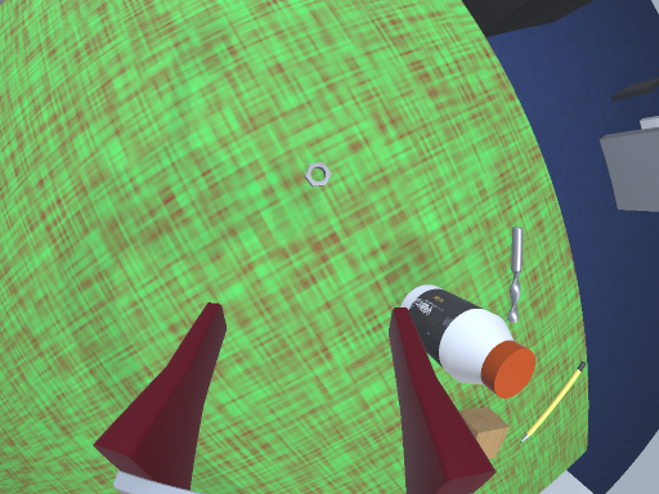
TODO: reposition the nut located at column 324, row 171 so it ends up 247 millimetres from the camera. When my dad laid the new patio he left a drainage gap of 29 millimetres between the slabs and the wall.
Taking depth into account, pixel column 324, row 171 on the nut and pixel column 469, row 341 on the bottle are 146 millimetres apart.
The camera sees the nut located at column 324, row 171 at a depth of 220 millimetres.
